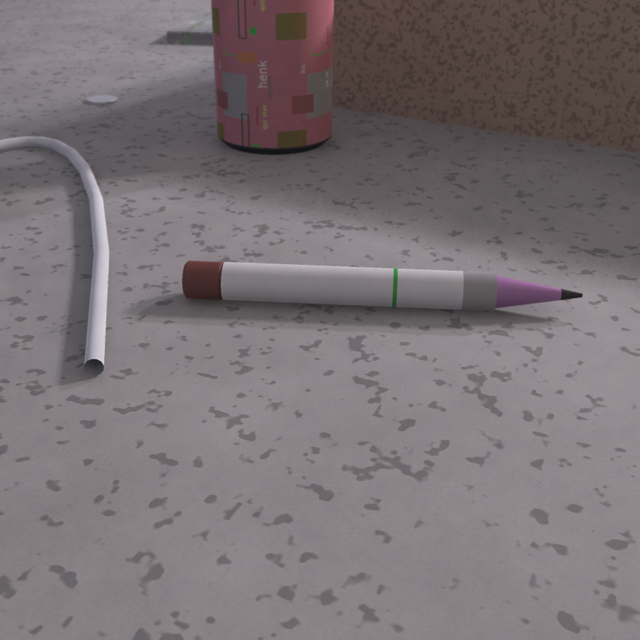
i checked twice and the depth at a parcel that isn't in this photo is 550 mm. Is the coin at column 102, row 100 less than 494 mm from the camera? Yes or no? no
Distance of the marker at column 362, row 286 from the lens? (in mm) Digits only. 306
